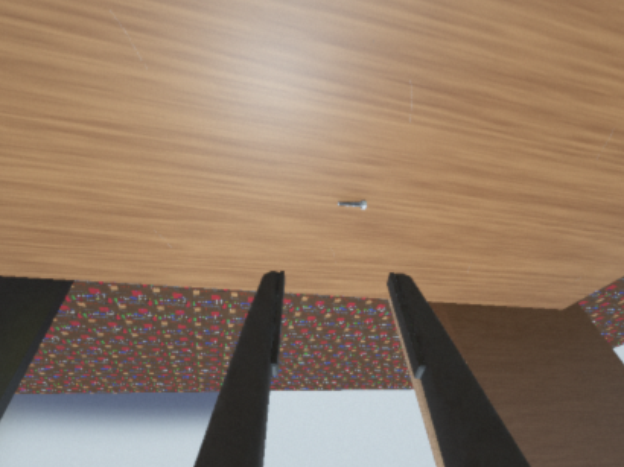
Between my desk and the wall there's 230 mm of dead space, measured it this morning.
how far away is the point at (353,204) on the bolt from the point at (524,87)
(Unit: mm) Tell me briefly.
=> They're about 127 mm apart.
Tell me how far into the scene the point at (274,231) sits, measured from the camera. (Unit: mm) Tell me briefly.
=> 258 mm from the camera.
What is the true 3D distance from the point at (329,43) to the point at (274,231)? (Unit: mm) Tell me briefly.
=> Approximately 151 mm.
